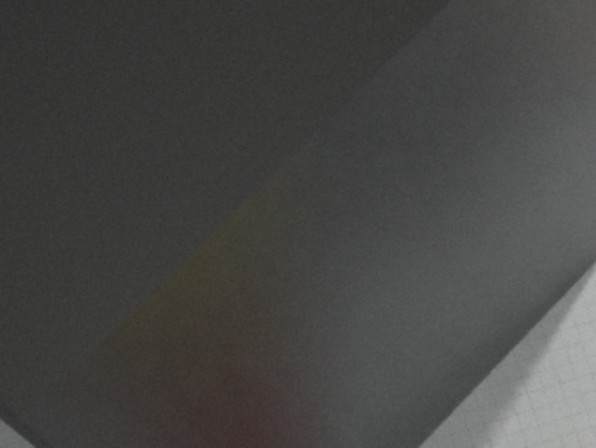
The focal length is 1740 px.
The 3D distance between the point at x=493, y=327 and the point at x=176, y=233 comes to 18.2 inches.
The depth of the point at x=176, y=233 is 15 inches.
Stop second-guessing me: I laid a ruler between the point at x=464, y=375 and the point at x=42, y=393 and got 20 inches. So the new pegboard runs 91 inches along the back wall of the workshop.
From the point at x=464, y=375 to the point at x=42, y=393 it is 20 inches.
